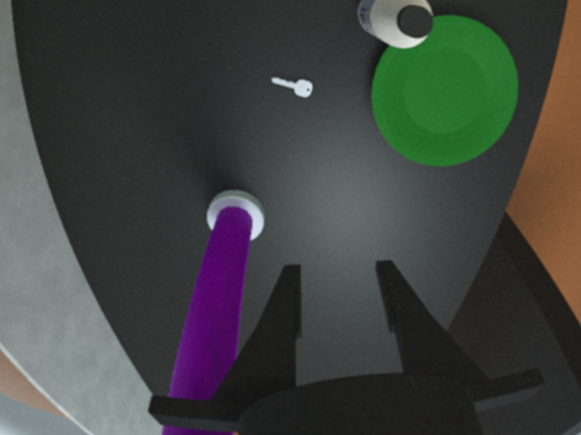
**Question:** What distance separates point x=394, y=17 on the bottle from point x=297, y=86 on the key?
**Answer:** Just about 18.2 centimetres.

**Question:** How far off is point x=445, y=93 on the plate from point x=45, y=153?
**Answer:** Roughly 64.1 centimetres.

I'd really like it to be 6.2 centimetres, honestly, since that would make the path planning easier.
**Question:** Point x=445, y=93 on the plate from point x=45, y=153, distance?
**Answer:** Somewhere around 64.1 centimetres.

